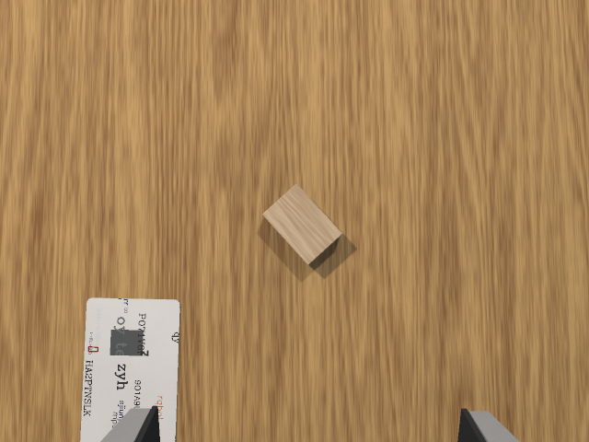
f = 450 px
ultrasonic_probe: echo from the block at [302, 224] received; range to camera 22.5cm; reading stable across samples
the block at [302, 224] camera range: 22.5cm
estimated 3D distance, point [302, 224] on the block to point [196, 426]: 11.9cm
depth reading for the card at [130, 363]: 23.4cm
